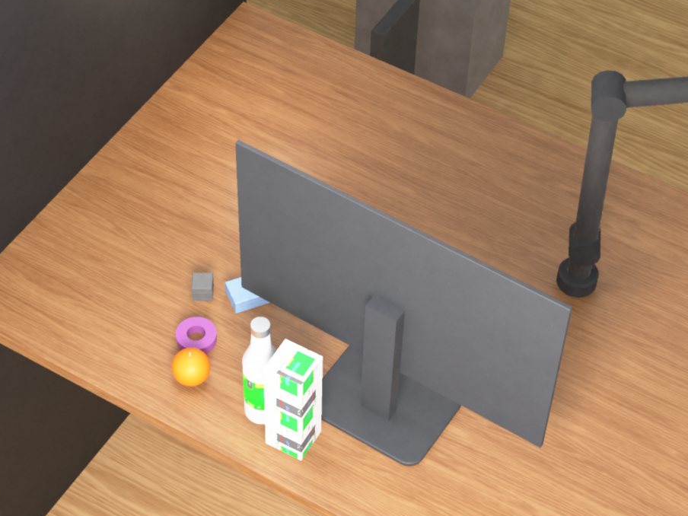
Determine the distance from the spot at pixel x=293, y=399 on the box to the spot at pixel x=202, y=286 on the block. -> 0.38 m
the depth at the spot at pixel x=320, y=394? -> 2.54 m
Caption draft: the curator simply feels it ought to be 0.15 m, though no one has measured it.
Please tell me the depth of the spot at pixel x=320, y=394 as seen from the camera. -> 2.54 m
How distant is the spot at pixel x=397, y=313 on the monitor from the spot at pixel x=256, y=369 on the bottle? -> 0.25 m
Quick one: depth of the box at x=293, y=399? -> 2.47 m
